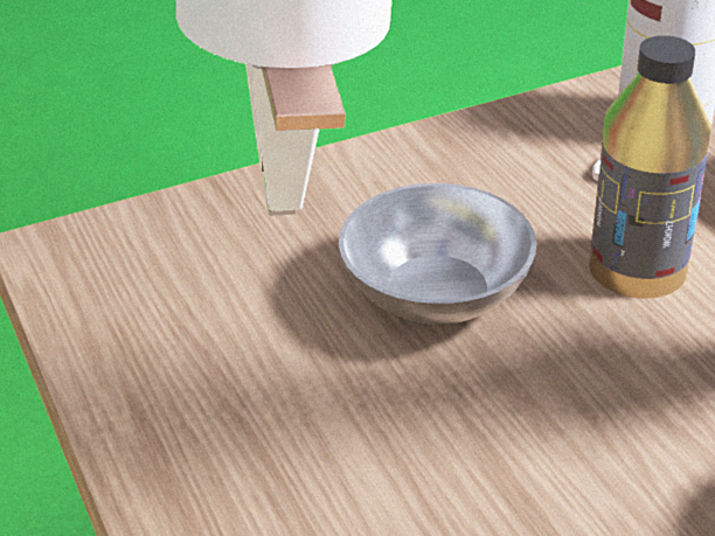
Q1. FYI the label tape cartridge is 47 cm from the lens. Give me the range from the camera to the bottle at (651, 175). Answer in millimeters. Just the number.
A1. 729

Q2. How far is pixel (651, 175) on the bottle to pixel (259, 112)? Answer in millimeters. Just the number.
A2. 326

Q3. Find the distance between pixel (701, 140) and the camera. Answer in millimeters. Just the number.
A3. 724

